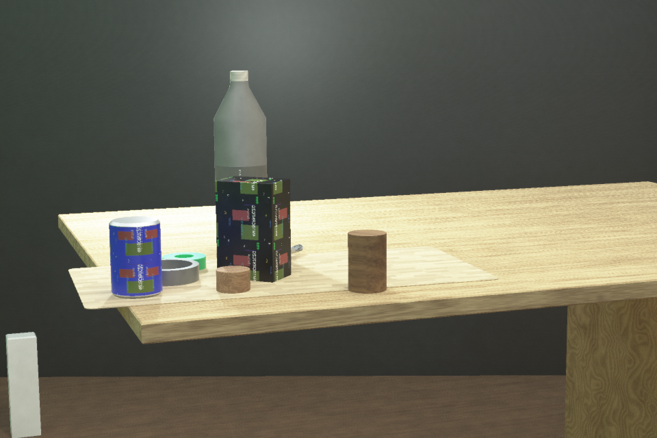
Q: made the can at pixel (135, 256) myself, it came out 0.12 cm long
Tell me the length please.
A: Roughly 0.12 metres. The 0.12 cm figure must have the wrong number or unit.
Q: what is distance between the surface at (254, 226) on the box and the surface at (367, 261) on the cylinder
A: approx. 0.2 metres
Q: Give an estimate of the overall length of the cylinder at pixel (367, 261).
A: approx. 0.09 metres
